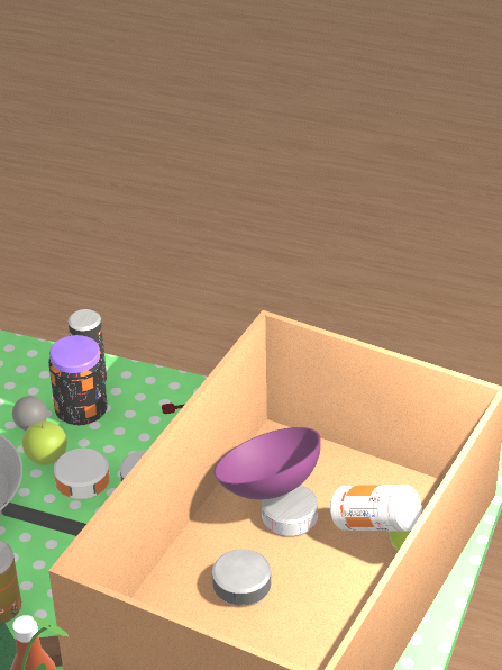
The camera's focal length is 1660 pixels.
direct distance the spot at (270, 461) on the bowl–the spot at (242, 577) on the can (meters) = 0.23
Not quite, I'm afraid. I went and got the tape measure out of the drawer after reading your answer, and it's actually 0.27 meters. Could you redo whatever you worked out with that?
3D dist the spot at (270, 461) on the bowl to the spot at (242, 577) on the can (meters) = 0.27
